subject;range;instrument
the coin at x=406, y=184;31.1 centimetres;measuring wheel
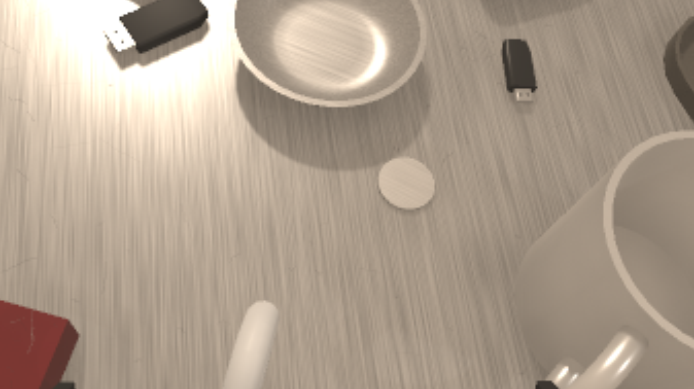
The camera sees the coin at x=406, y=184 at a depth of 31.1 centimetres.
